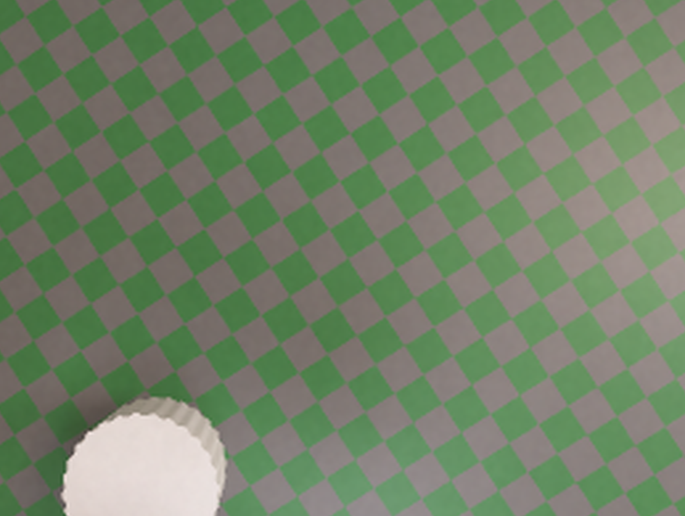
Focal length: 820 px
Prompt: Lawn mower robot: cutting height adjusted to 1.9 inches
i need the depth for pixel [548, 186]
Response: 9.6 inches.

